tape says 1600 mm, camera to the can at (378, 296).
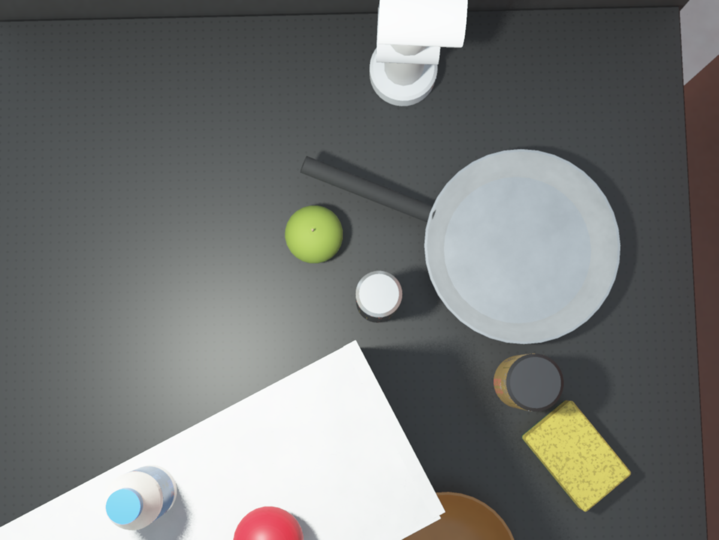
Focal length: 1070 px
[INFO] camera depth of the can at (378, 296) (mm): 1600
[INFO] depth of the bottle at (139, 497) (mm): 1228
